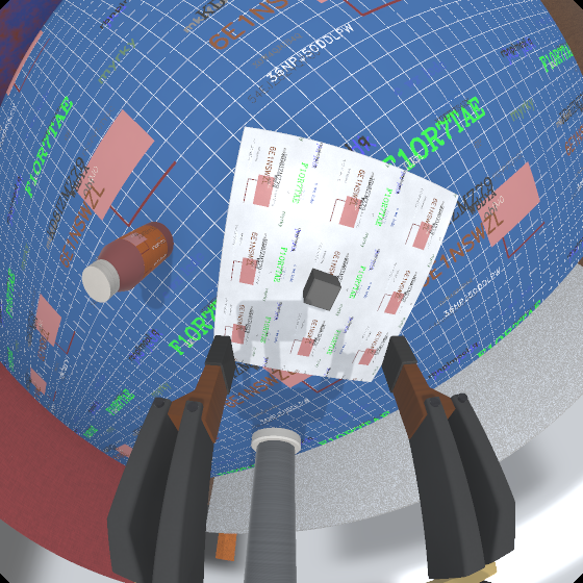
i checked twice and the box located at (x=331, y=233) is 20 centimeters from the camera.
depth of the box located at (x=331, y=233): 20 centimeters
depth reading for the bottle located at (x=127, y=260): 15 centimeters
